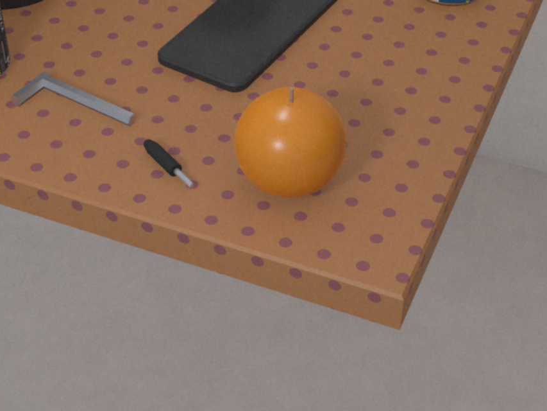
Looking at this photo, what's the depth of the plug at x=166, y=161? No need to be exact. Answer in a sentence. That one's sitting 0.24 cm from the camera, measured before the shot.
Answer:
About 72 cm, going by the photo. Is 0.24 cm a typo?
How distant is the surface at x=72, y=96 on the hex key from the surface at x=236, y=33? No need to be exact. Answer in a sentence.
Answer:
My estimate is 13 cm.
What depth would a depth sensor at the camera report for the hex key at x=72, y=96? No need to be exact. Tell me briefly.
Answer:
Looks like 78 cm.
